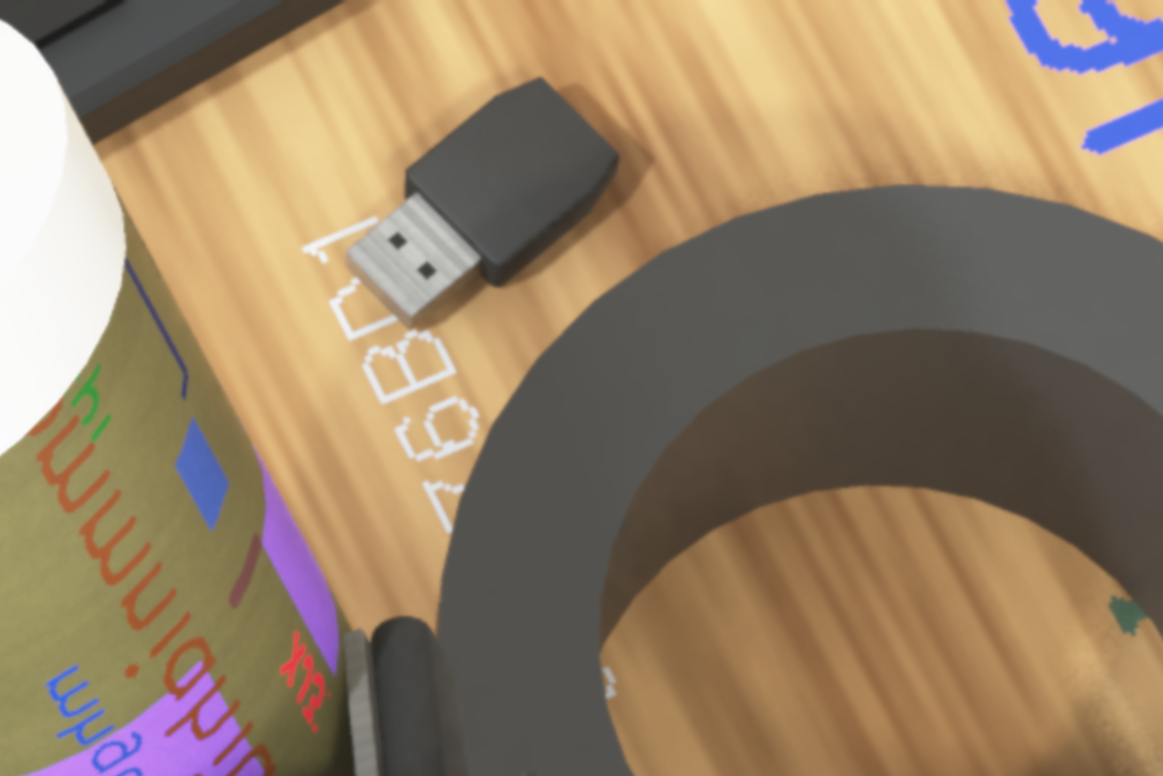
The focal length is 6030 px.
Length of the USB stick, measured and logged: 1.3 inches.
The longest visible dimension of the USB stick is 1.3 inches.
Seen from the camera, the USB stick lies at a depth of 28.1 inches.
